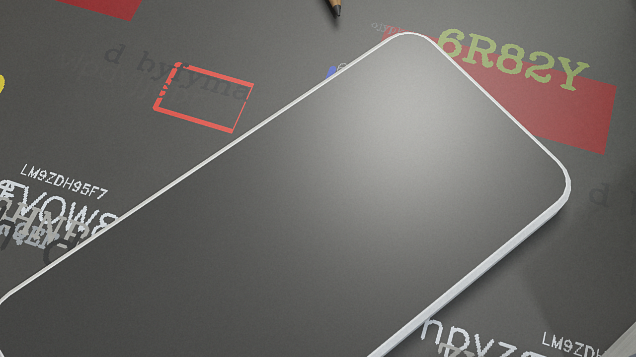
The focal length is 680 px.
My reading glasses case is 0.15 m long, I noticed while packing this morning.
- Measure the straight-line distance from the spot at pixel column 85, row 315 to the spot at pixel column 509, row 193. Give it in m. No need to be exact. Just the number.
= 0.12
